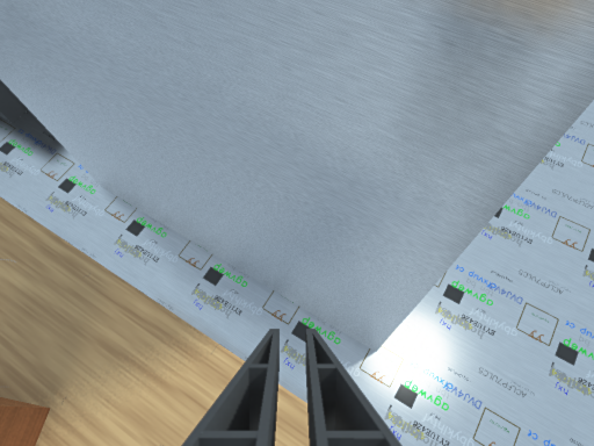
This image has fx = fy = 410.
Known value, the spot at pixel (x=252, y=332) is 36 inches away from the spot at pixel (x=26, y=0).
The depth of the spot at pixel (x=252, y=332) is 46.4 inches.
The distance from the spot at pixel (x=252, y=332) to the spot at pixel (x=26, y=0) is 36 inches.
